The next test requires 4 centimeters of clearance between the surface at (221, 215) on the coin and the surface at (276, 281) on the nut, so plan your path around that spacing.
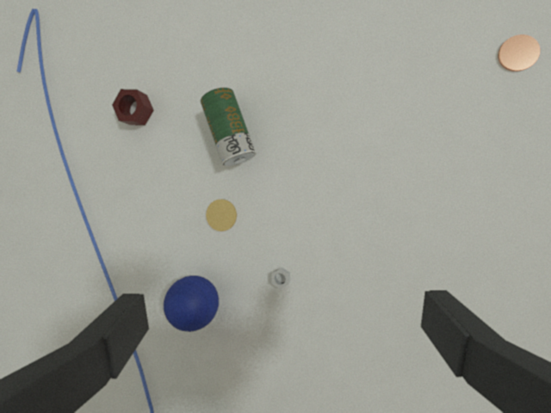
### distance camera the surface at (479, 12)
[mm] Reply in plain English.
It's about 189 mm away.

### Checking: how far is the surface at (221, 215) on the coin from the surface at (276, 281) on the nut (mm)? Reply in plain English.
roughly 66 mm

